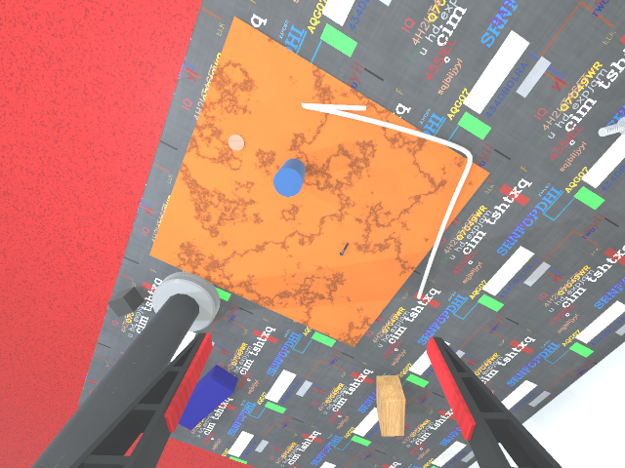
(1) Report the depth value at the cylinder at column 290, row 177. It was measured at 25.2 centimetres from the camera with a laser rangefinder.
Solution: 25.2 centimetres.
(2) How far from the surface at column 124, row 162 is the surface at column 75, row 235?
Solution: 43.3 centimetres.
